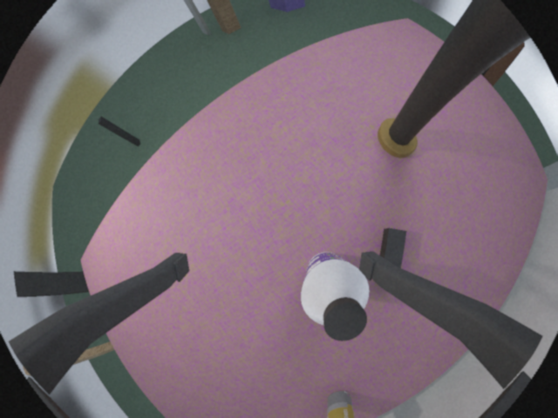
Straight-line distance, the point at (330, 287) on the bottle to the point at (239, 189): 28.2 cm.
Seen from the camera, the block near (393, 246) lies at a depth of 27.8 cm.
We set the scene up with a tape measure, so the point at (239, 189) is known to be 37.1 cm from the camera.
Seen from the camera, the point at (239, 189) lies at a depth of 37.1 cm.
